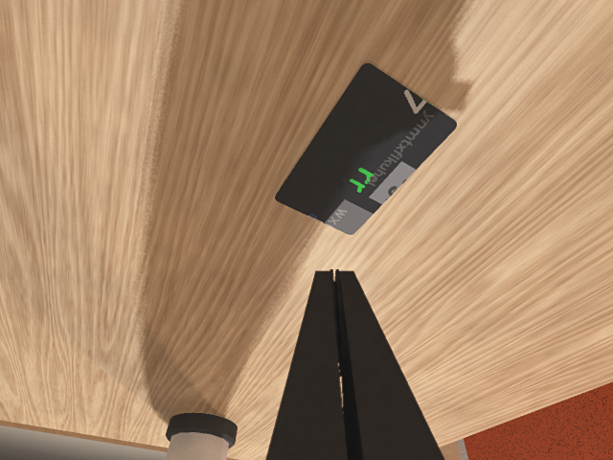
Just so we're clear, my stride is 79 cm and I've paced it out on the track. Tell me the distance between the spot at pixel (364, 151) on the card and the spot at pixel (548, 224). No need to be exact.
12 cm
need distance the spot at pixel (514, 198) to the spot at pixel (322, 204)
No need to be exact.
10 cm
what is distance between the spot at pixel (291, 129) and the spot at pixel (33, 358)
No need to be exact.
37 cm
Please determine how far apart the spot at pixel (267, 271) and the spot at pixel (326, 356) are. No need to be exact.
16 cm
